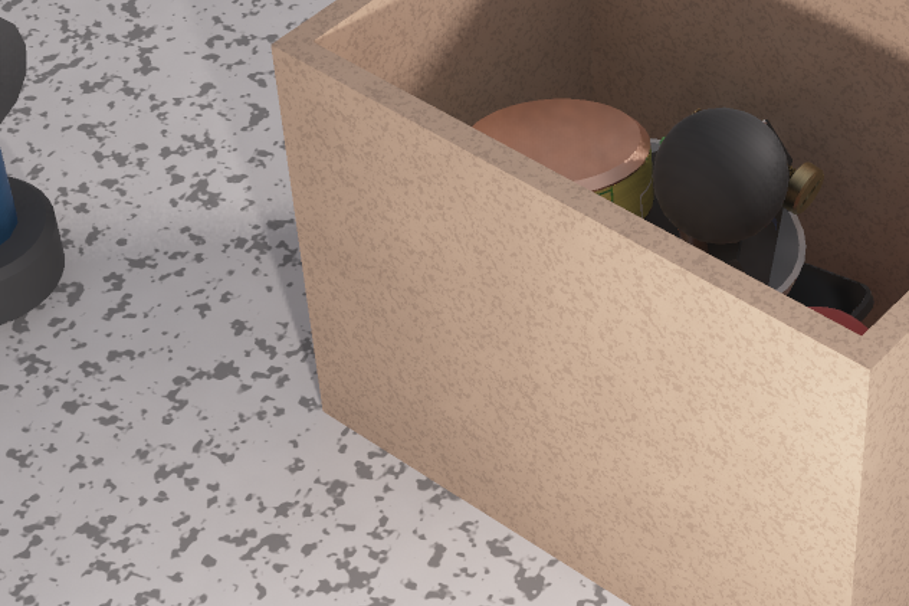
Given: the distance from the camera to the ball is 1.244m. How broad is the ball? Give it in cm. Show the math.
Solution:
Depth ≈ 124.4 cm (from the question)
Opposite edges: (653, 176), (788, 176)
Apparent size = 788 - 653 = 135 px
Focal length ≈ 2420 px
Real size = depth · apparent size / focal length = 124.4 · 135 / 2420 = 6.9 cm
